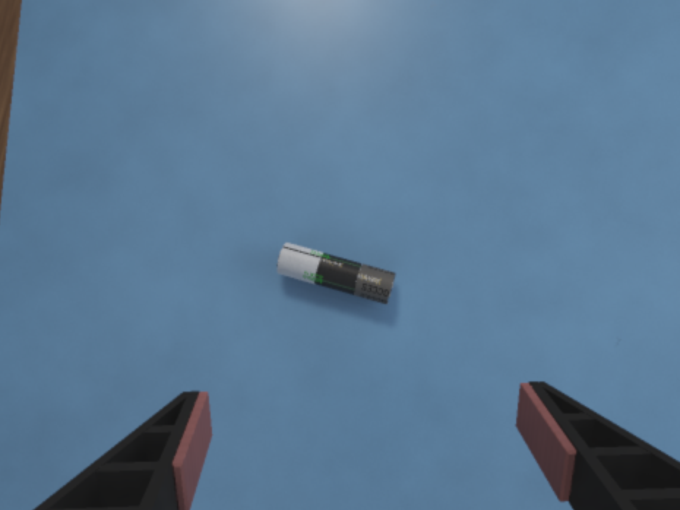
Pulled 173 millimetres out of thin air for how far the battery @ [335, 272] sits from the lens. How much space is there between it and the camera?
233 millimetres
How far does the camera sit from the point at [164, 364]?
248 millimetres
